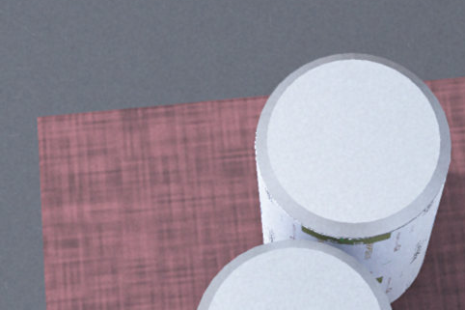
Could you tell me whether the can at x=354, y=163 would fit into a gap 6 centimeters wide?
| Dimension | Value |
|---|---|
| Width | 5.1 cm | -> Yep.
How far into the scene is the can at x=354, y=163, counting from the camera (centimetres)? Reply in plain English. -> The depth is 40.8 centimeters.
